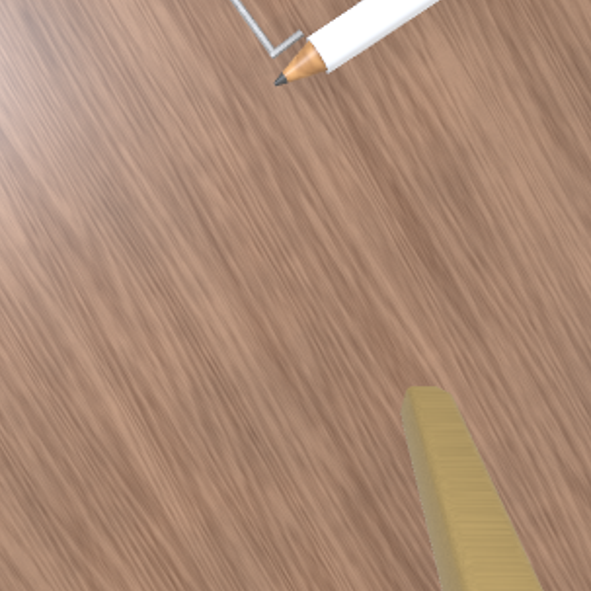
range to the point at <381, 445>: 13 inches
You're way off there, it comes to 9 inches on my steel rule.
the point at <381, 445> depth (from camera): 9 inches
